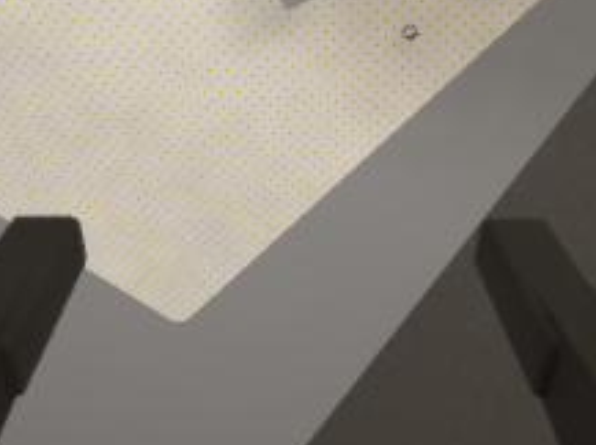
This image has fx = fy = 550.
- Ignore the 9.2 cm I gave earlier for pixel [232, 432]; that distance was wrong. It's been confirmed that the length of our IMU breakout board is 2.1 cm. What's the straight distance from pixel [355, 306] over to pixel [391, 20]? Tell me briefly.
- Measured in 3D, the distance from pixel [355, 306] to pixel [391, 20] is 26.1 cm.
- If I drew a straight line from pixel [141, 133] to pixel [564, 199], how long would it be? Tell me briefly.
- Measured point to point, pixel [141, 133] and pixel [564, 199] are 128 cm apart.
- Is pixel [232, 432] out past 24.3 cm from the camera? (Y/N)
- Y
